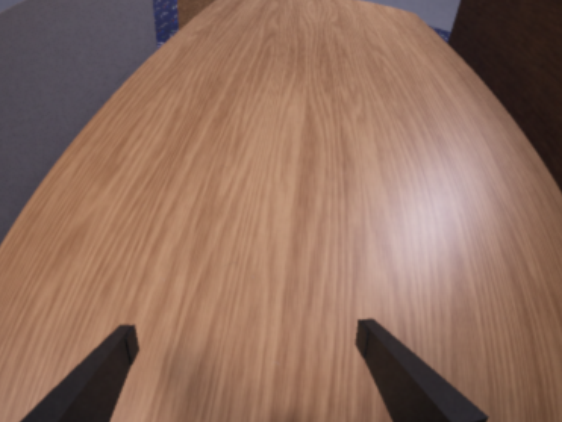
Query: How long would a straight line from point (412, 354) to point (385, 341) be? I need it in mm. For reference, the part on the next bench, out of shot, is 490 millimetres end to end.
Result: 16 millimetres
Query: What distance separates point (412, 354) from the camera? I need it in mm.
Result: 116 millimetres
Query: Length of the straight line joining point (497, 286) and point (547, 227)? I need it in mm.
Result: 136 millimetres
